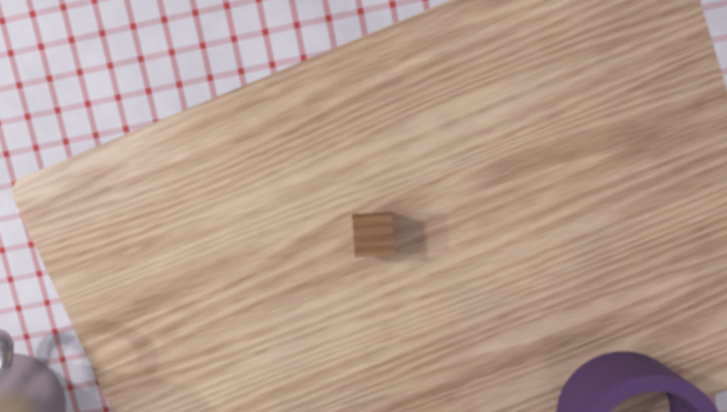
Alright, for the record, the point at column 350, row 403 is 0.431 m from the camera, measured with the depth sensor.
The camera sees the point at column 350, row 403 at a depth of 0.431 m.
